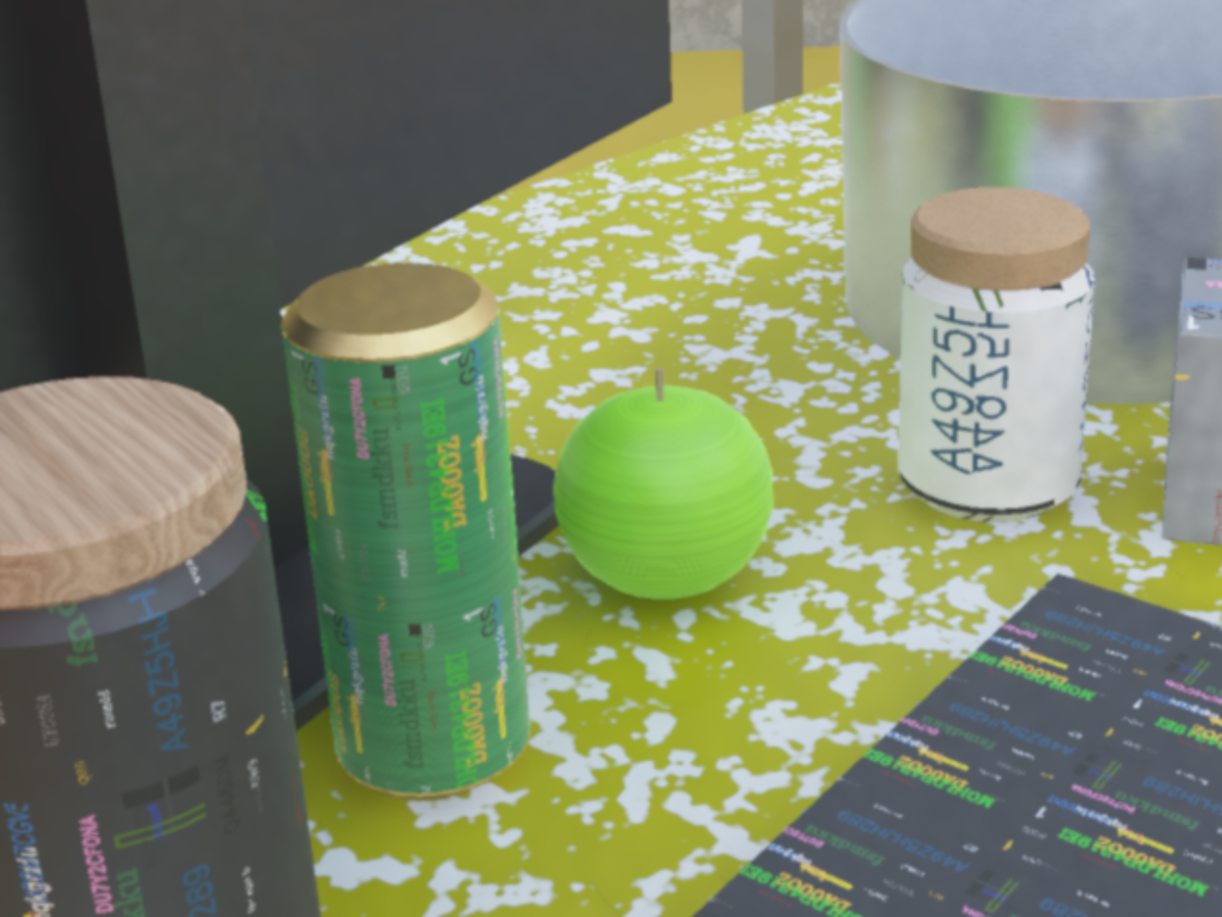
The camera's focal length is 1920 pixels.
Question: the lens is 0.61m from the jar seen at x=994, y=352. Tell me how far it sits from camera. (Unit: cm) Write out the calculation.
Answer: Distance ≈ 61.0 cm (your figure)
Answer: 61.0 cm
